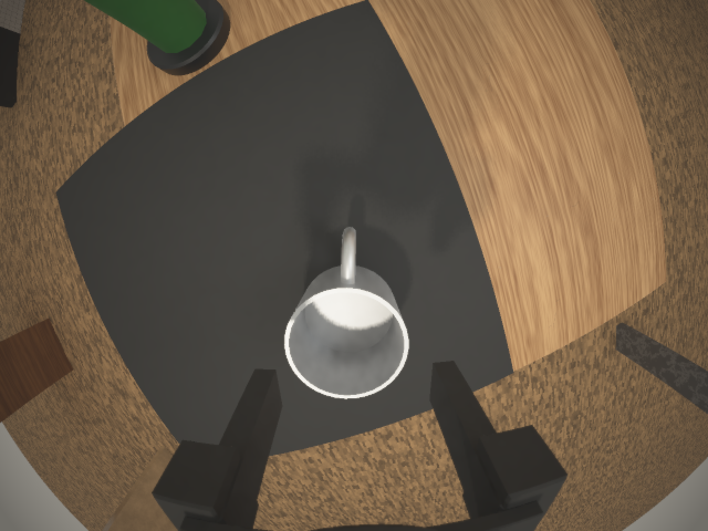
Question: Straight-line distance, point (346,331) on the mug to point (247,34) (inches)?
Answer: 12 inches

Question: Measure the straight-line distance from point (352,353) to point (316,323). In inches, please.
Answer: 1.7 inches

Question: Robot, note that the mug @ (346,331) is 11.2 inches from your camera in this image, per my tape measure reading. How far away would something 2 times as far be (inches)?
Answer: 22.4 inches

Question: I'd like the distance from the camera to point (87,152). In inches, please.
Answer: 42 inches

